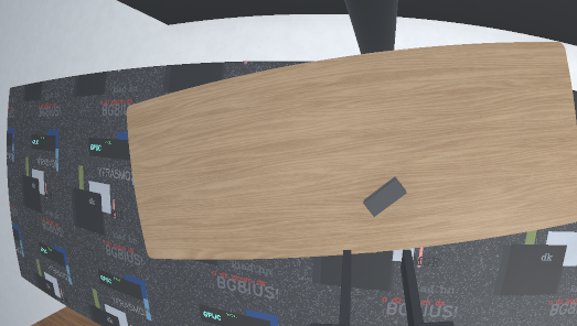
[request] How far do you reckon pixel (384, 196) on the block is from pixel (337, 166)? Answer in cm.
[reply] Around 7.1 cm.
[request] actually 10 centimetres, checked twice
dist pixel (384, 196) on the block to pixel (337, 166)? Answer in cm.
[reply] 10 cm.
